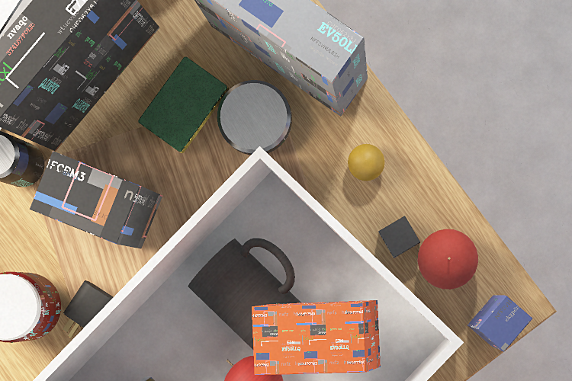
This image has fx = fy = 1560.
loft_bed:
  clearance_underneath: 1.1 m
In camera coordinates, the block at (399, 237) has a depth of 1.8 m.
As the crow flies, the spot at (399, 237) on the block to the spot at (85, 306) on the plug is 0.4 m.
